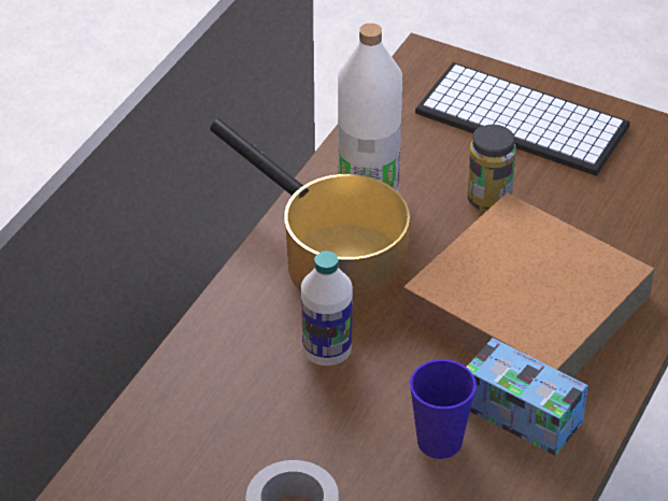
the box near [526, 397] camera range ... 2.35 meters.
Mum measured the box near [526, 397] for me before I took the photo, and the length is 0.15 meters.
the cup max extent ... 0.12 meters.
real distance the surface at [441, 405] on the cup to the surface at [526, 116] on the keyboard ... 0.59 meters.
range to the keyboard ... 2.7 meters.
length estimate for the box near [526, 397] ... 0.15 meters.
